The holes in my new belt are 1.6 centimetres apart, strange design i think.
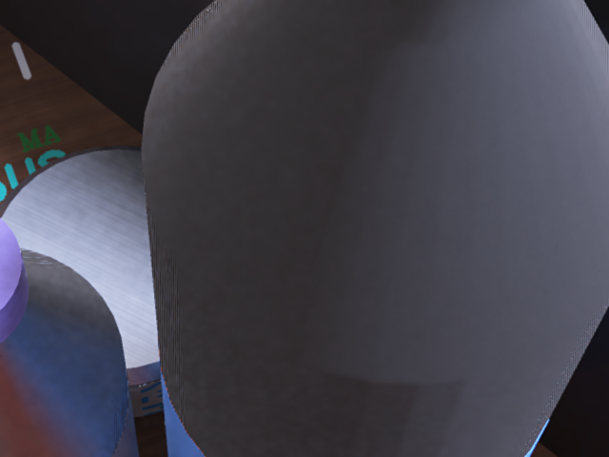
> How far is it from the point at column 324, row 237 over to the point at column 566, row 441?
approx. 26.2 centimetres
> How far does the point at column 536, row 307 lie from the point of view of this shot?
approx. 23.6 centimetres
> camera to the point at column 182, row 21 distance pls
approx. 44.7 centimetres
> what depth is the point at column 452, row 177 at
approx. 21.7 centimetres
